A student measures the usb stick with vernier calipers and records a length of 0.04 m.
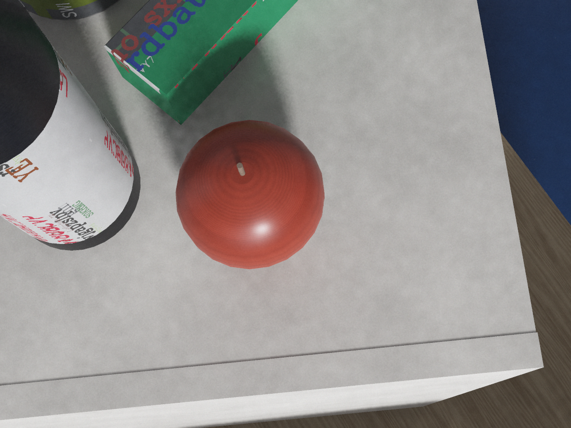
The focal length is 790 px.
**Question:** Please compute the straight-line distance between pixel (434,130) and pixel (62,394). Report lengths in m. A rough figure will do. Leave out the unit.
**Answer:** 0.23

